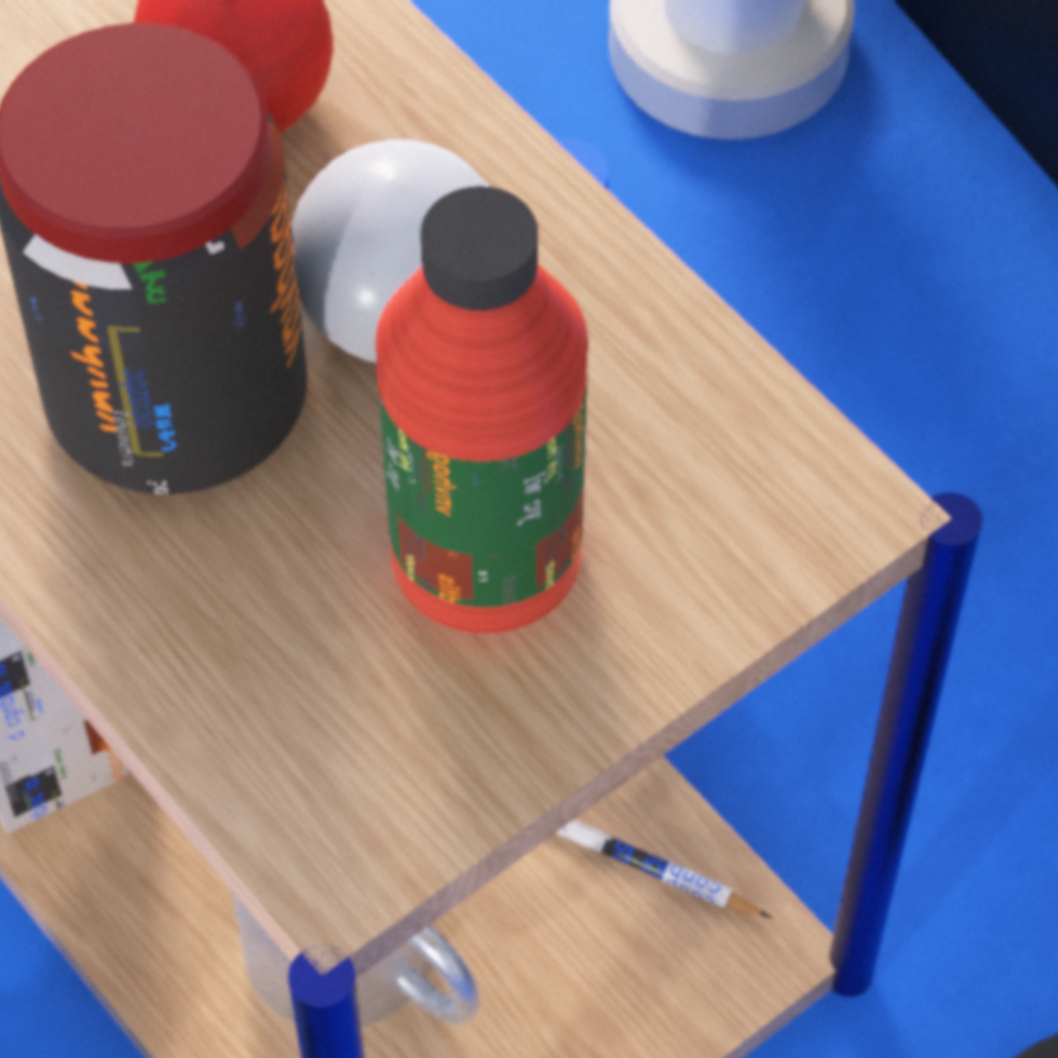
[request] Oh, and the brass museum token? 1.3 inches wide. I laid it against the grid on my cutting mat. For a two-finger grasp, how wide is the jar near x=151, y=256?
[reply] ~3.1 inches
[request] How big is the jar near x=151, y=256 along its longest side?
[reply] ~5.5 inches
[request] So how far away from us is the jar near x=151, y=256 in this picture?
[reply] ~32.3 inches
